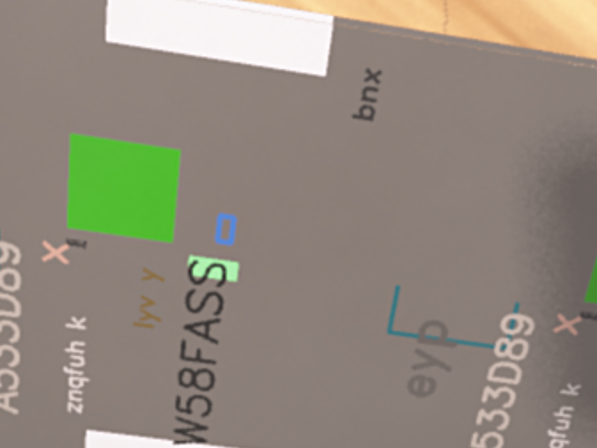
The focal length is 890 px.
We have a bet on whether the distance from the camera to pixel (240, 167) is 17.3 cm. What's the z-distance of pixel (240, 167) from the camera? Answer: About 15.1 cm
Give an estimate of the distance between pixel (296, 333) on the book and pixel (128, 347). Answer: About 3.1 cm
